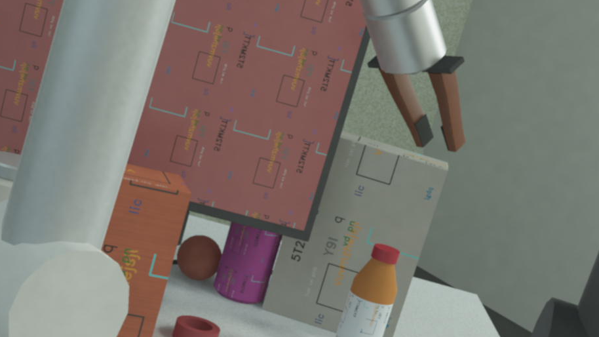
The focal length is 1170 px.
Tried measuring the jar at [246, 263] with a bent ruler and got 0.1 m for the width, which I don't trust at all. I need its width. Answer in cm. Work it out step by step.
Distance from the camera ≈ 142.1 cm
Endpoints: (220, 257), (271, 272)
Apparent size = √((271 − 220)² + (272 − 257)²) = 53 px
Real size = distance from the camera × apparent size / focal length = 142.1 × 53 / 1170 = 6.4 cm
